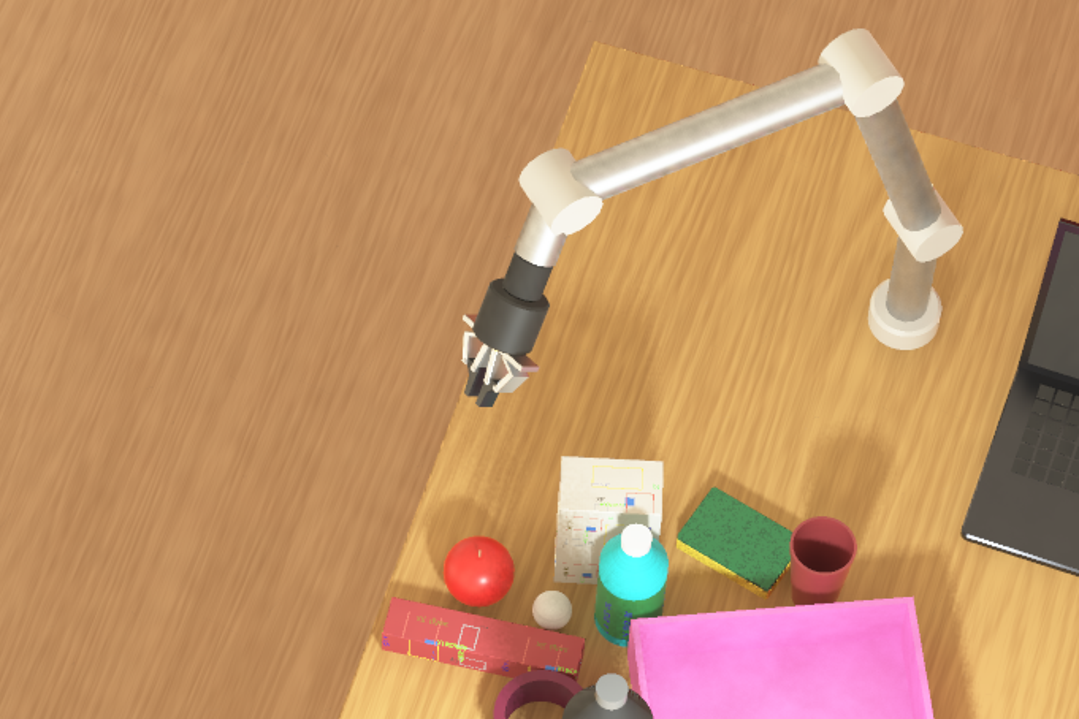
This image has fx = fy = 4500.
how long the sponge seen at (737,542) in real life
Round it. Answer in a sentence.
It's 11 cm long.

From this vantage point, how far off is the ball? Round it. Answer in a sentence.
I'd estimate 453 cm.

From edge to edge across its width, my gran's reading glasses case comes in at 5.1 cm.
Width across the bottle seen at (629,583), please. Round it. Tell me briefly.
Around 7 cm across.

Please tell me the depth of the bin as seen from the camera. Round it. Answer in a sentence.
That's 451 cm.

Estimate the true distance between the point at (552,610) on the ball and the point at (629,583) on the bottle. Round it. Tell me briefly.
Somewhere around 12 cm.

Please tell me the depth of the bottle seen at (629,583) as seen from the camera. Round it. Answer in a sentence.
I'd say 445 cm.

